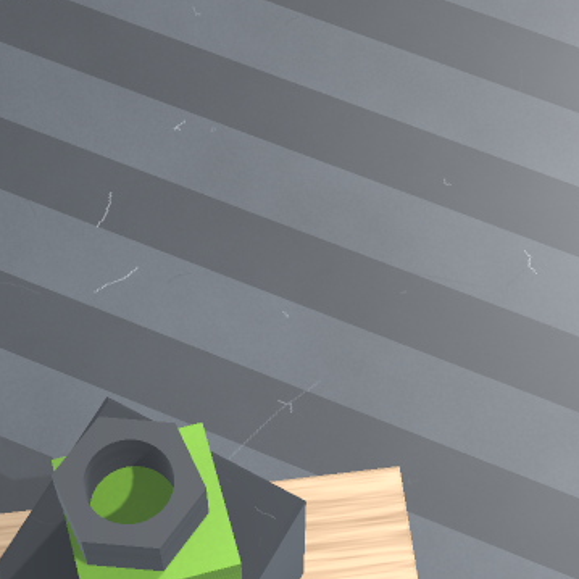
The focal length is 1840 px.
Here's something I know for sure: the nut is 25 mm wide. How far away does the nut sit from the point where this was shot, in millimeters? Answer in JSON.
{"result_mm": 349}
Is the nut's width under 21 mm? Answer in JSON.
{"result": false}
